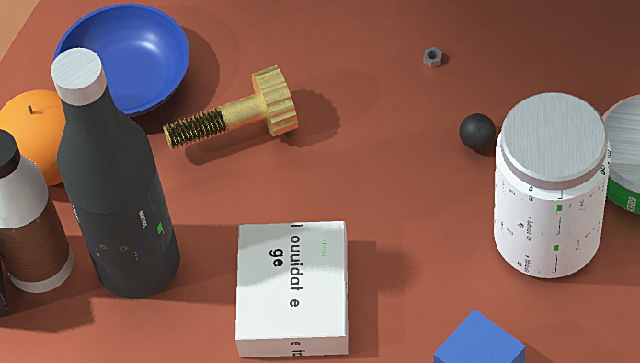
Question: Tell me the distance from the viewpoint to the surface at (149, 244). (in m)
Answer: about 1.179 meters

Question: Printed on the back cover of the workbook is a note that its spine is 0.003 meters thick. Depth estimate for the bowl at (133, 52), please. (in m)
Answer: about 1.336 meters

